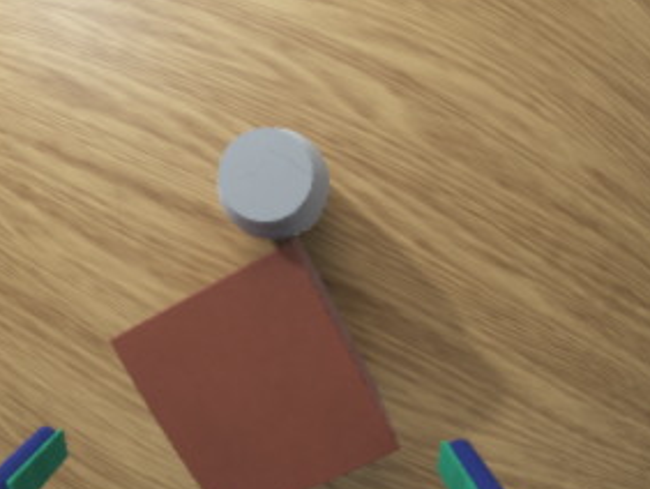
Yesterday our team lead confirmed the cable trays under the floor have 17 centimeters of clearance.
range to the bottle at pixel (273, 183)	14 centimeters
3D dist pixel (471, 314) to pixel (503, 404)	6 centimeters
